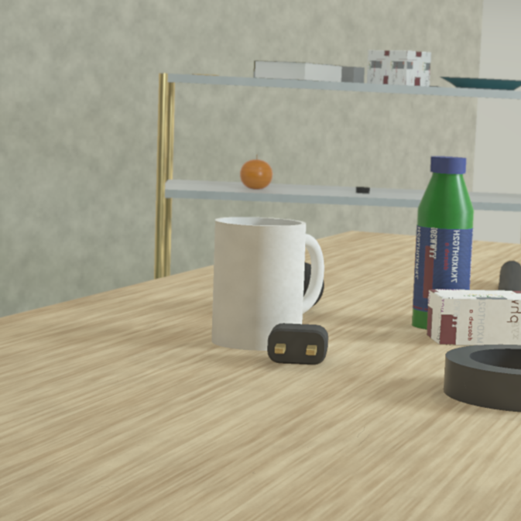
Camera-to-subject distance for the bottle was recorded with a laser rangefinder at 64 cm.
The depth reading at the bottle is 64 cm.
